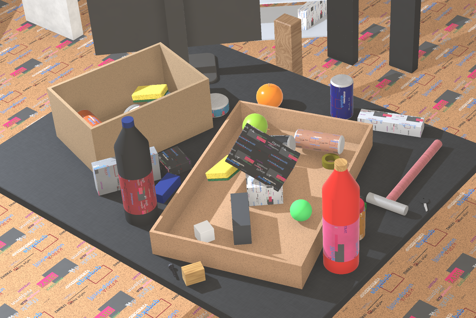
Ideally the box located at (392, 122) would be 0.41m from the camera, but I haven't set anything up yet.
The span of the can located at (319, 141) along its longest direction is 0.14m.
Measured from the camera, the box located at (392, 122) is 3.01m away.
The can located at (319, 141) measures 0.05m across.
